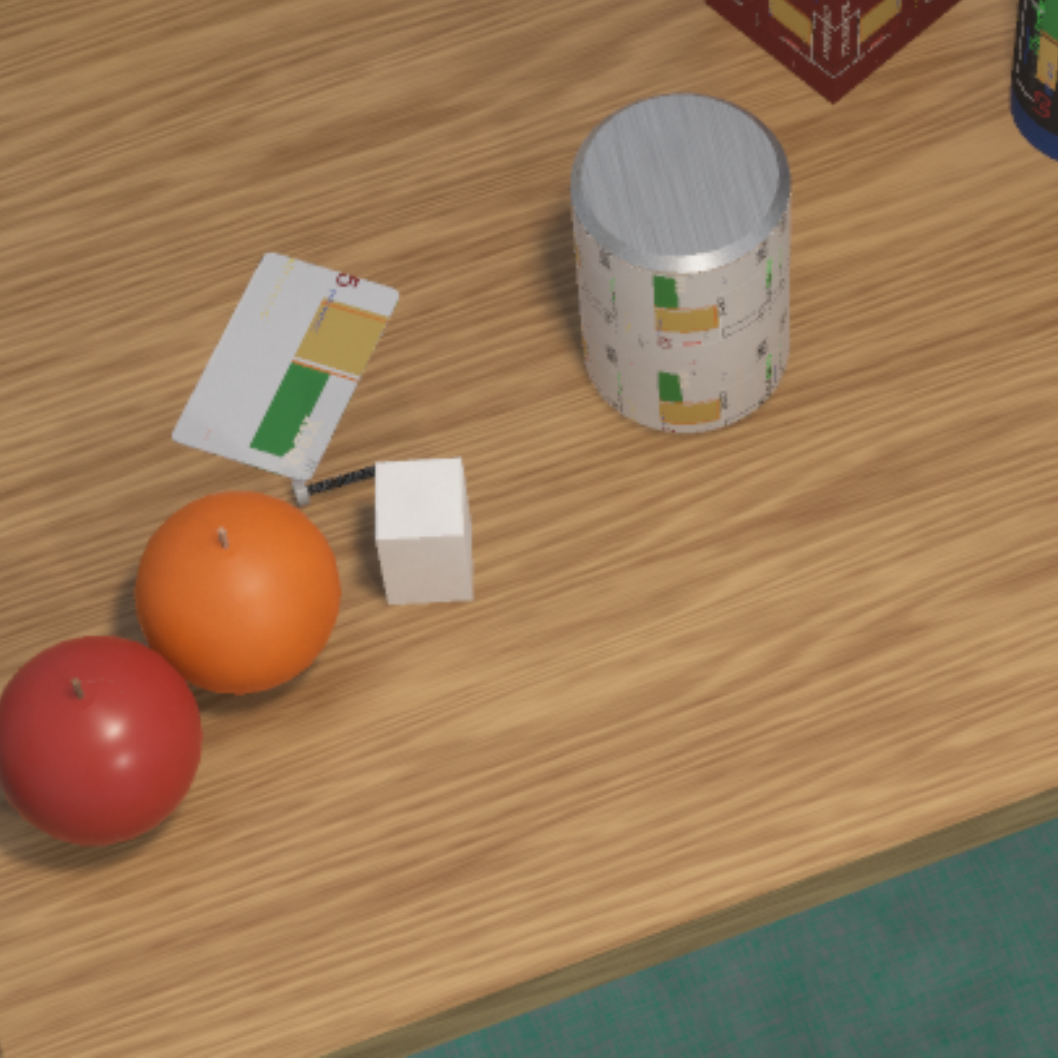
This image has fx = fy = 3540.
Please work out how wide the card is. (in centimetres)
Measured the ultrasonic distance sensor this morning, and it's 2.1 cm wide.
approximately 5.5 cm
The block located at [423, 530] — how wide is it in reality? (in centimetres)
approximately 3.1 cm
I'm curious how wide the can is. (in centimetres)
approximately 7.1 cm
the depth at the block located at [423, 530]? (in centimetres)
approximately 118.4 cm
